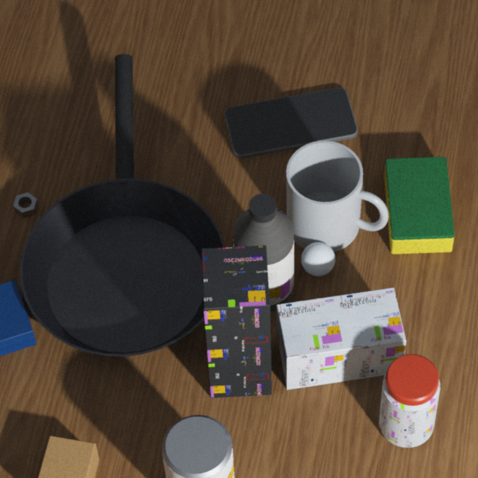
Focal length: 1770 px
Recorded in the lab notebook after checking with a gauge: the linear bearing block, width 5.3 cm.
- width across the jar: 6 cm.
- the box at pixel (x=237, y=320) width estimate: 7 cm.
